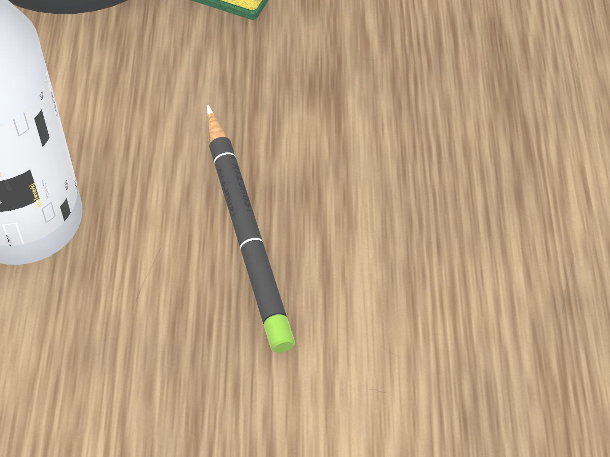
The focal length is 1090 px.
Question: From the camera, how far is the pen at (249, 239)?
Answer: roughly 47 cm

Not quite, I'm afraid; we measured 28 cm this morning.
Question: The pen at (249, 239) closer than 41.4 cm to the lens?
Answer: yes

